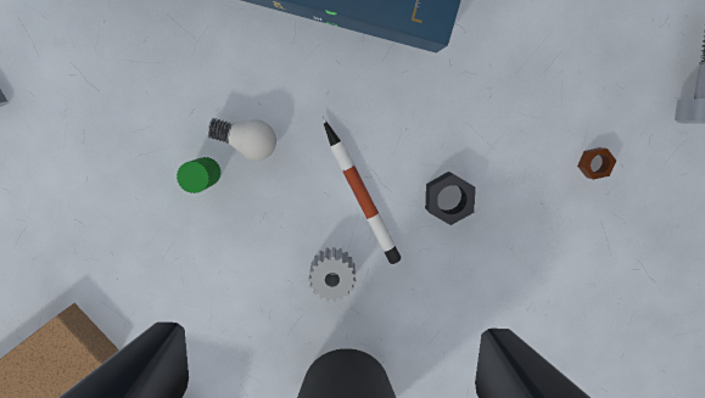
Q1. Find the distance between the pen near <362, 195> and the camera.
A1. about 27.7cm

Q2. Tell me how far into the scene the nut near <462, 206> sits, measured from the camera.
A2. about 27.9cm

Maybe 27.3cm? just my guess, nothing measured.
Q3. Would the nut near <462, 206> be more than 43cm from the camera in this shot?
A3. no

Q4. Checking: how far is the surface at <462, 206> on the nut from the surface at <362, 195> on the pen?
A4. about 5.8cm

